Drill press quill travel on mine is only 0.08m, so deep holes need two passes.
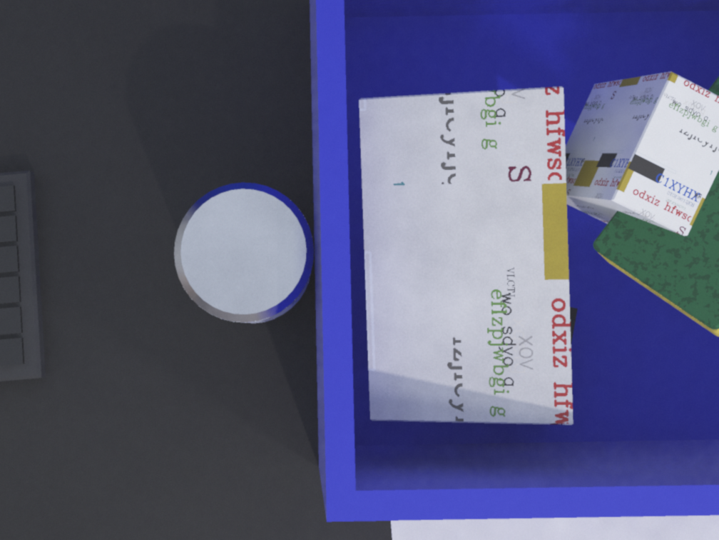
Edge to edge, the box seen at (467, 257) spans 0.1m.
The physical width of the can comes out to 0.07m.
